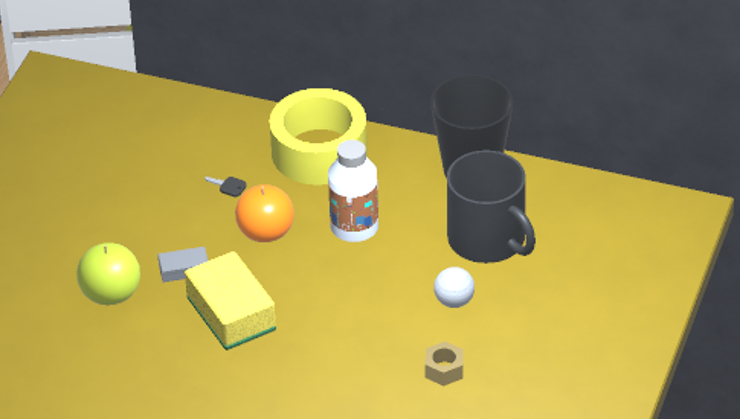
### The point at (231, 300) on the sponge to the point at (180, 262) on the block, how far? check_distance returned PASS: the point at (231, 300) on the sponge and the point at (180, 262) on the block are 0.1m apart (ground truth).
0.1m

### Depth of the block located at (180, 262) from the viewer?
3.2m

